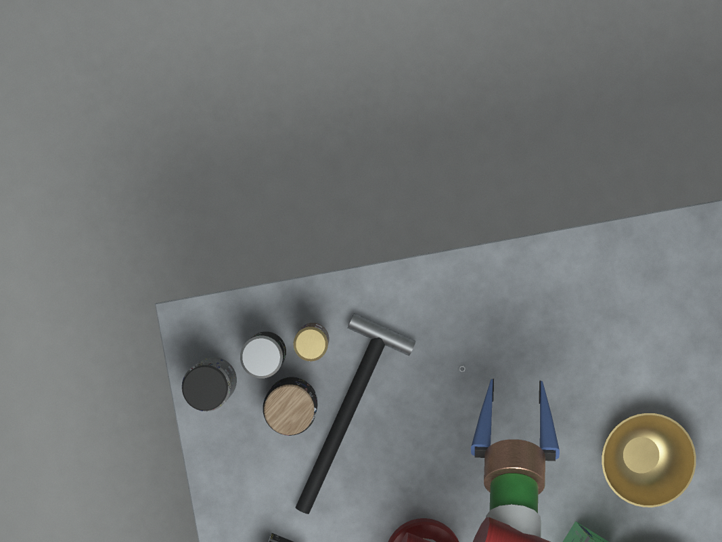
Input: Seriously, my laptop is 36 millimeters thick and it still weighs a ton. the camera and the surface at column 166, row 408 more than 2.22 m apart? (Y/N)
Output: Y
